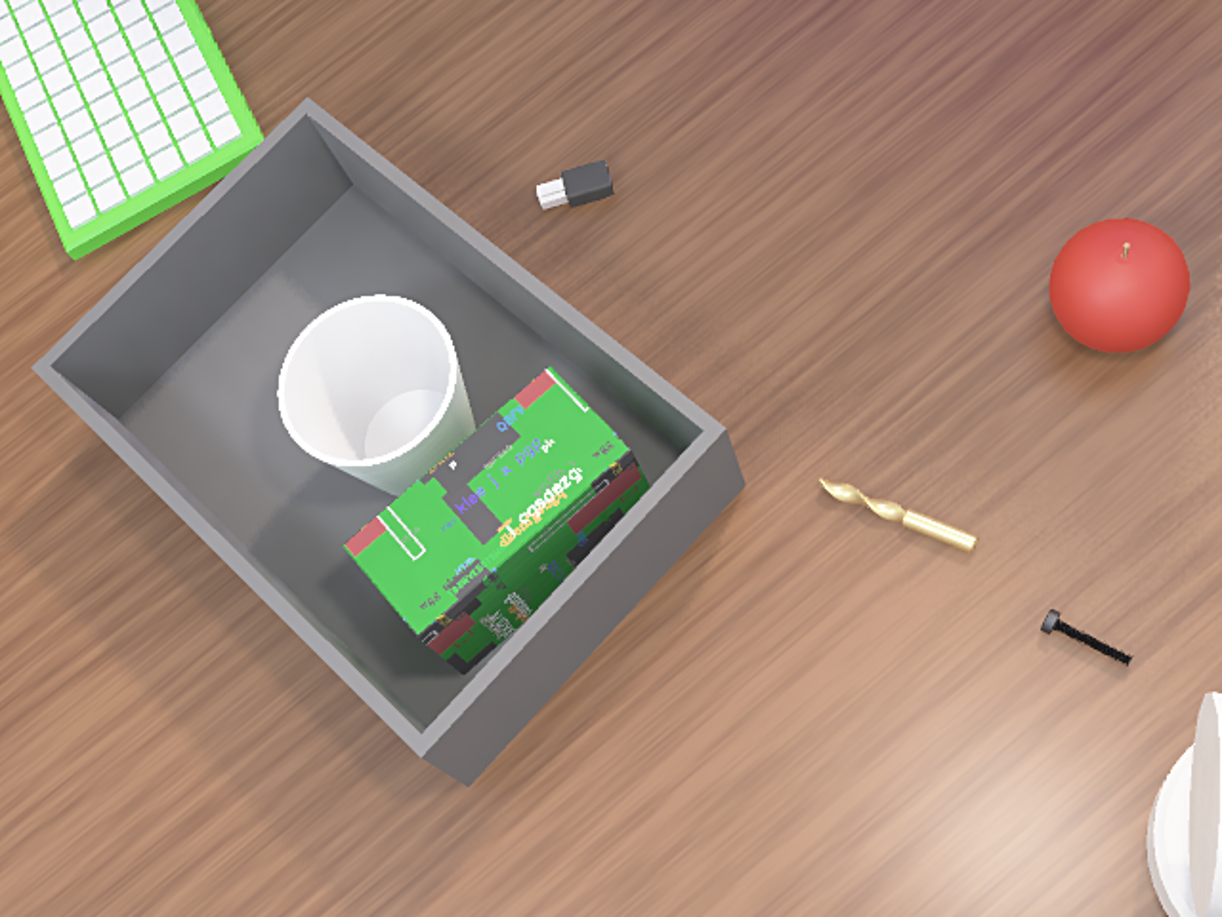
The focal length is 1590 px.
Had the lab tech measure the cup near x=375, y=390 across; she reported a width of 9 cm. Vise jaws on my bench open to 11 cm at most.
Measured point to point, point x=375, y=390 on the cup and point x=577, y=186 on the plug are 16 cm apart.
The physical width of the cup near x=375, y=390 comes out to 9 cm.
